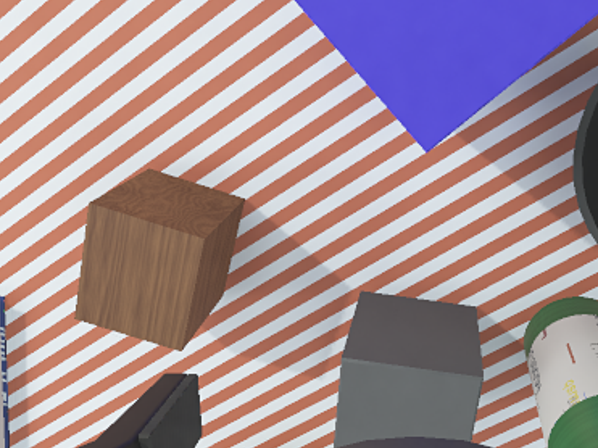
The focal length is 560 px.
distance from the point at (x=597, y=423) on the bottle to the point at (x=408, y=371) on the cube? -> Approximately 6.5 cm.
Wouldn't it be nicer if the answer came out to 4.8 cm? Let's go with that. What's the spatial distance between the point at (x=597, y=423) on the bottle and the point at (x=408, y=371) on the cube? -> Approximately 6.5 cm.
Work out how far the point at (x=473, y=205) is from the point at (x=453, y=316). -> Approximately 4.8 cm.
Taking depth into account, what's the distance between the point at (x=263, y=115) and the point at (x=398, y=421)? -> Approximately 13.1 cm.
